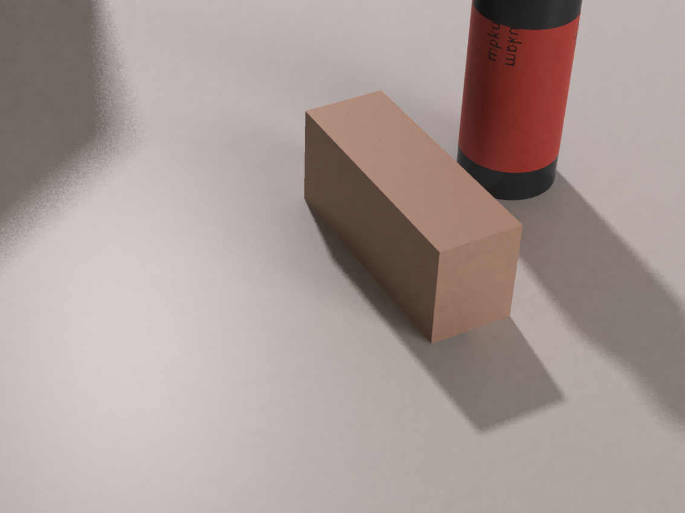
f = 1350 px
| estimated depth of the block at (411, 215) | 20.2 in. |
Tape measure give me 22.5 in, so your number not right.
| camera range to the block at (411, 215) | 22.5 in. |
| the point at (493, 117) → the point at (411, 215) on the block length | 3.7 in. |
